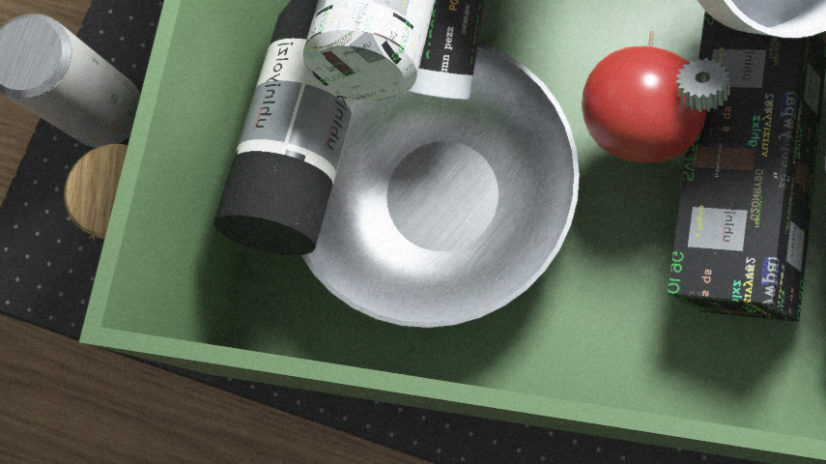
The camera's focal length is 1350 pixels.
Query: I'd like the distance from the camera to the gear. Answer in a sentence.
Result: The depth is 776mm.
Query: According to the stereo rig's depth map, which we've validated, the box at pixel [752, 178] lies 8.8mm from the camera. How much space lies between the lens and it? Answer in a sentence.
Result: About 816mm, going by the photo. Is 8.8mm a typo?
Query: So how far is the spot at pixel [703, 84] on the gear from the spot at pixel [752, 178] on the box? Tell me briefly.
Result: About 77mm apart.
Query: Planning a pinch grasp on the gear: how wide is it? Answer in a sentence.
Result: I'd say 30mm.
